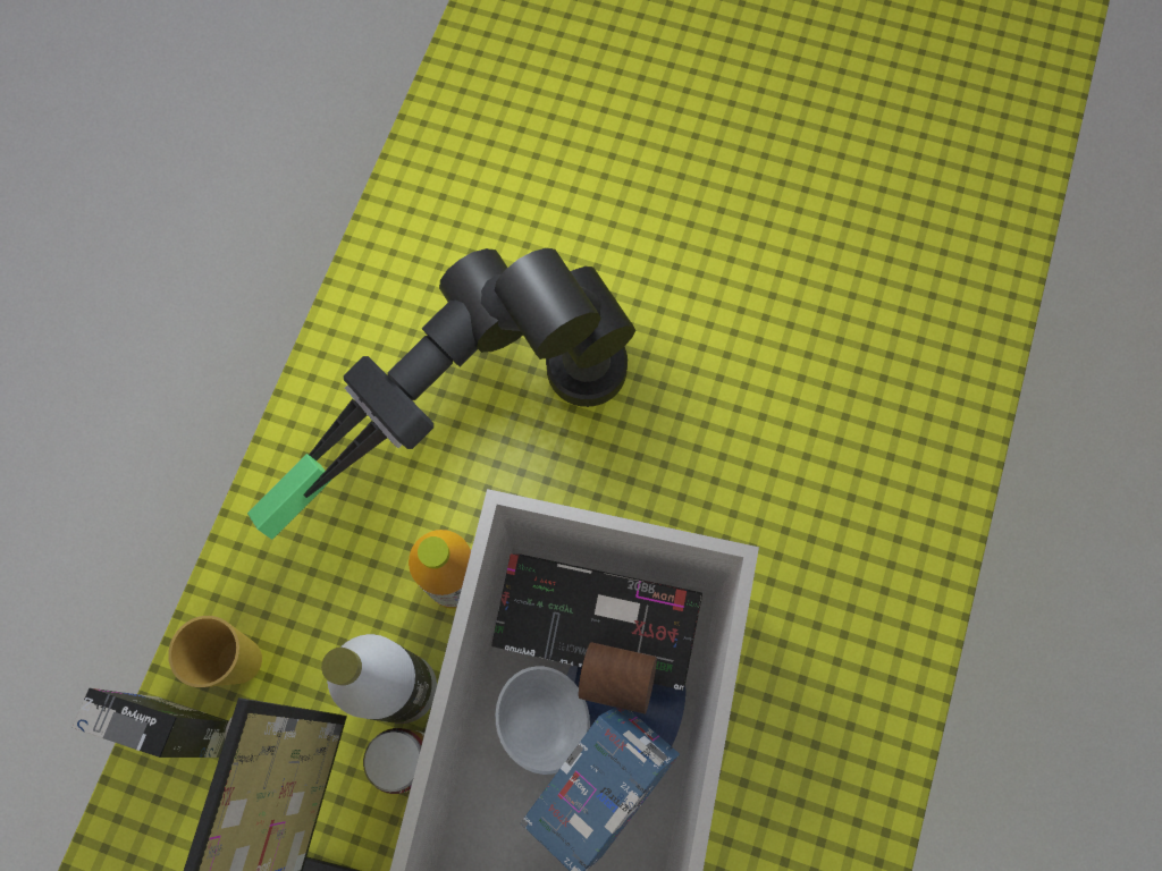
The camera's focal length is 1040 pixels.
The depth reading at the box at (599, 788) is 0.933 m.
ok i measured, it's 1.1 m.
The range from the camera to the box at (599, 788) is 1.1 m.
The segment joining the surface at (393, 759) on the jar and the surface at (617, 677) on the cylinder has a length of 0.288 m.
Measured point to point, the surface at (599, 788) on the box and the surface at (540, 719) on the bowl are 0.132 m apart.
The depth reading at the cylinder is 1.132 m.
